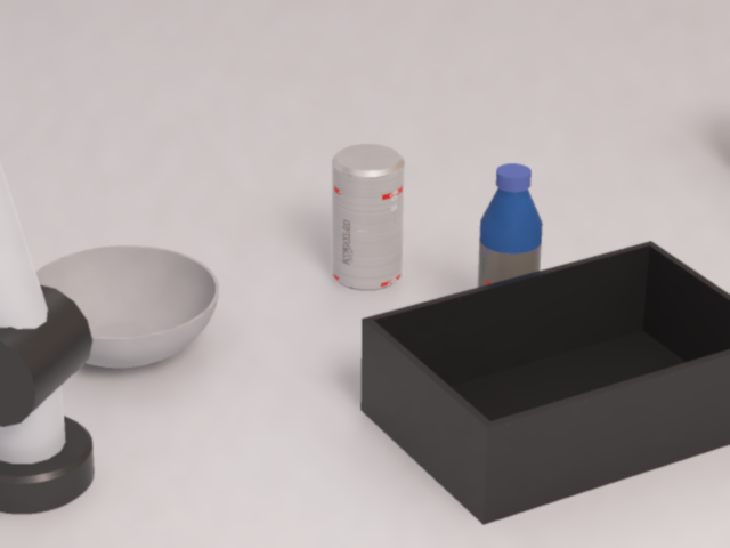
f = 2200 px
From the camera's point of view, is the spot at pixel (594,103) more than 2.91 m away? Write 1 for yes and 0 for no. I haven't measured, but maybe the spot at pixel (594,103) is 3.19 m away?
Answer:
0
